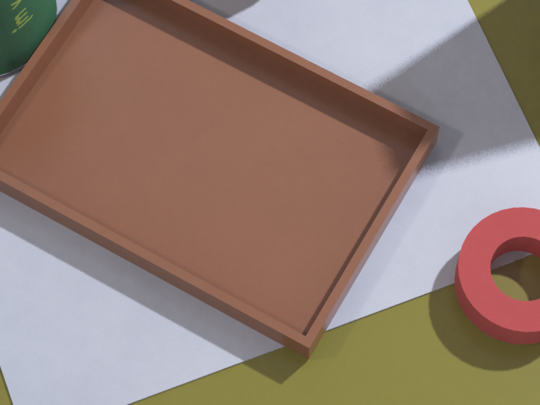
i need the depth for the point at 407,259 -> 31.5 inches.
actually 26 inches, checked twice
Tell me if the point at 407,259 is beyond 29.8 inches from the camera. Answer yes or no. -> No.
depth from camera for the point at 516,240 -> 25.6 inches.
